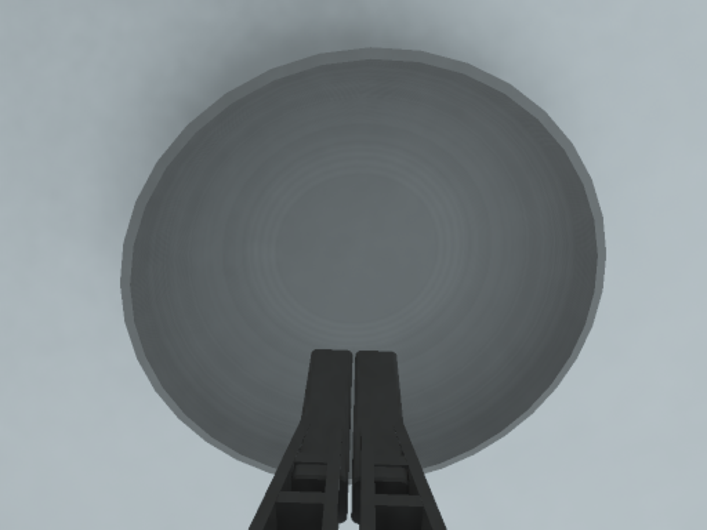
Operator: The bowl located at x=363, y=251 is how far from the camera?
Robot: about 22.2 cm
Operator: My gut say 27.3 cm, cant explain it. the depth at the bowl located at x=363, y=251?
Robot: about 22.2 cm
